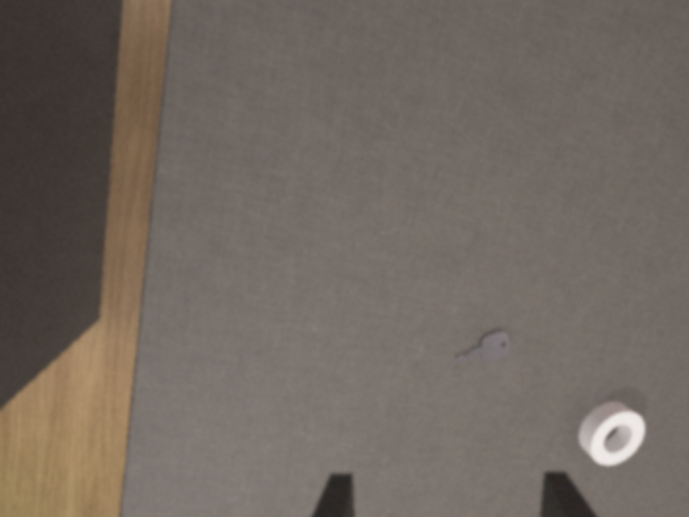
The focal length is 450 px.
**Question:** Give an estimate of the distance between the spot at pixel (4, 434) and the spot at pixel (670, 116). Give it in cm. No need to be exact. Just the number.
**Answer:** 152

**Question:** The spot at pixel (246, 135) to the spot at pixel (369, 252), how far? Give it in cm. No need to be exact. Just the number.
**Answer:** 10

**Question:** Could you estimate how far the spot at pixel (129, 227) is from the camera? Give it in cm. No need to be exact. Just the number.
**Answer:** 118

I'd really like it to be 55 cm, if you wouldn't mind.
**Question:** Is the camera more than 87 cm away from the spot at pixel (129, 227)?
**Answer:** yep

